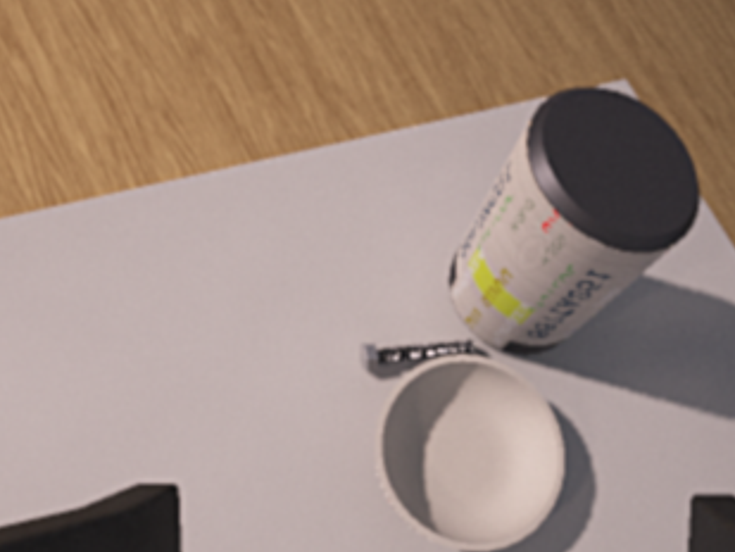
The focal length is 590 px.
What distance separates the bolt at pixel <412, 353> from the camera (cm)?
27.6 centimetres
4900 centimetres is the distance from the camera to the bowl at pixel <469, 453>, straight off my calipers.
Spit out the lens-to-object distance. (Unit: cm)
I think there's been a mix-up: it looks like 26 centimetres, not 4900 centimetres.
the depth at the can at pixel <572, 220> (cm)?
20.3 centimetres
